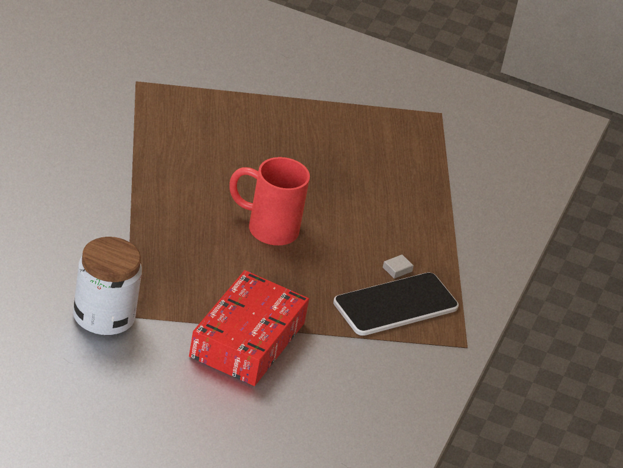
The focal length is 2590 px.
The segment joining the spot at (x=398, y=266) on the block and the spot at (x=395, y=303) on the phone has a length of 0.07m.
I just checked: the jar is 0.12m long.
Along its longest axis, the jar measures 0.12m.
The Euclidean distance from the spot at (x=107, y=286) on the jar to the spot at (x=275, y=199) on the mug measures 0.29m.
